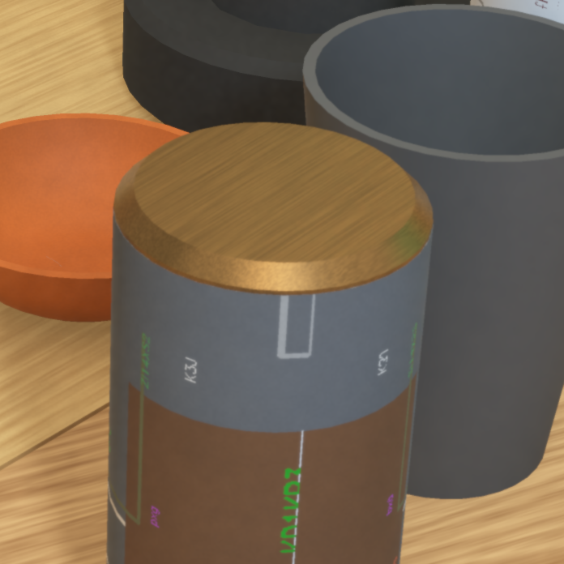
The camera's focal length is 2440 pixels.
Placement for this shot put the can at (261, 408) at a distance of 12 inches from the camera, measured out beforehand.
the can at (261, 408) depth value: 12 inches.
